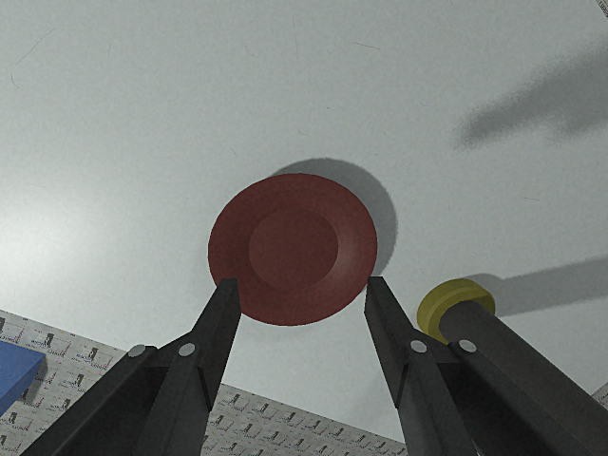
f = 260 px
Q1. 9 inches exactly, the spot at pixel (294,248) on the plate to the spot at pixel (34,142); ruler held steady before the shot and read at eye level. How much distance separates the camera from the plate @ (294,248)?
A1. ~10.2 inches

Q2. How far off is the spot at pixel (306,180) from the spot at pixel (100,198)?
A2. ~7.1 inches

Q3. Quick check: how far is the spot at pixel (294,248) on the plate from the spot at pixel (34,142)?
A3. 9 inches

